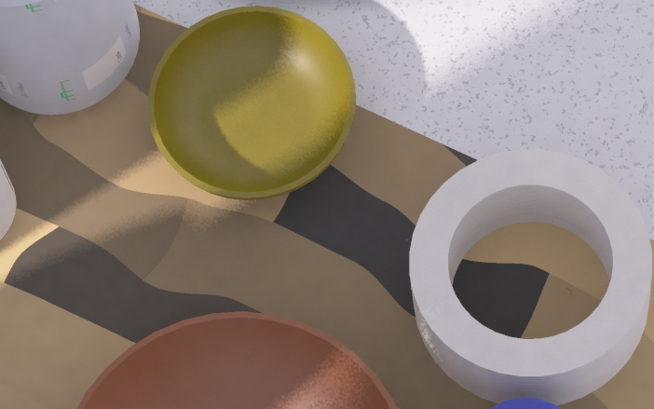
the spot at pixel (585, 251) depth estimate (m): 1.4
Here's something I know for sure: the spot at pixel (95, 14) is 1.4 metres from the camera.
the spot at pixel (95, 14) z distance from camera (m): 1.4
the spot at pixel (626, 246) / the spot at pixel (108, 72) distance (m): 0.3
